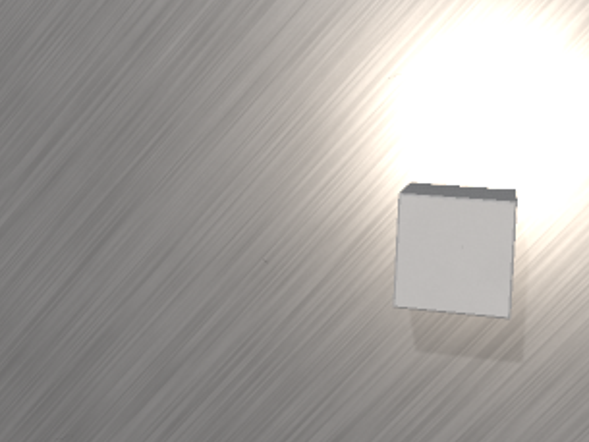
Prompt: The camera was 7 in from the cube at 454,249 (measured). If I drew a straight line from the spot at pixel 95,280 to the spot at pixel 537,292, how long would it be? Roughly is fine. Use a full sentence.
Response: Measured point to point, the spot at pixel 95,280 and the spot at pixel 537,292 are 4 in apart.

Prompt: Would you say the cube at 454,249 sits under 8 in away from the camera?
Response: Yes.

